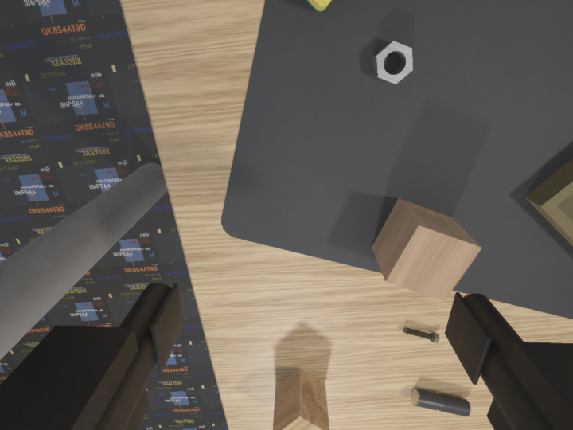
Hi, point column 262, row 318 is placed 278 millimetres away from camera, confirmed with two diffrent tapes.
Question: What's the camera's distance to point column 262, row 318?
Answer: 278 millimetres from the camera.

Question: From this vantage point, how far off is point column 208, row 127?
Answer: That's 214 millimetres.

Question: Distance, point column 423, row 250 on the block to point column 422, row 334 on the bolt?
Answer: It comes to 111 millimetres.

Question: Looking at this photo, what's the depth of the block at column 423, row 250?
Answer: 199 millimetres.

